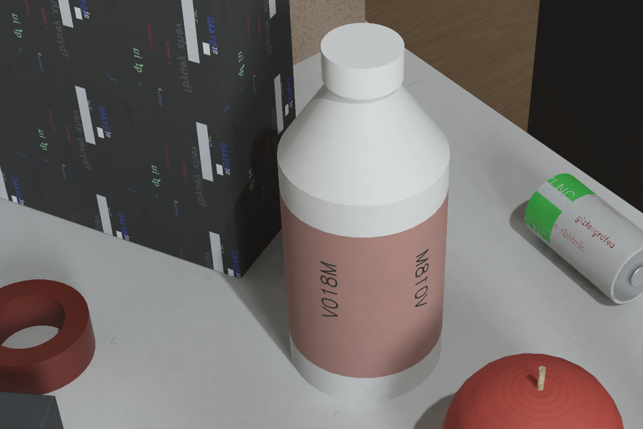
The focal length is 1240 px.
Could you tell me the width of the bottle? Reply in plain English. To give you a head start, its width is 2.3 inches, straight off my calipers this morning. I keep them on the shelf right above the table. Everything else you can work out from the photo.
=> Edge to edge, the bottle spans 2.3 inches.
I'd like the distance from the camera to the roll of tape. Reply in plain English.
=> The camera depth at the roll of tape is 18.5 inches.
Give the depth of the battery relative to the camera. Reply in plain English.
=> The battery has a depth from the camera of 20.1 inches.
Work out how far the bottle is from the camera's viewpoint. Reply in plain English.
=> In camera coordinates, the bottle has a depth of 16.4 inches.
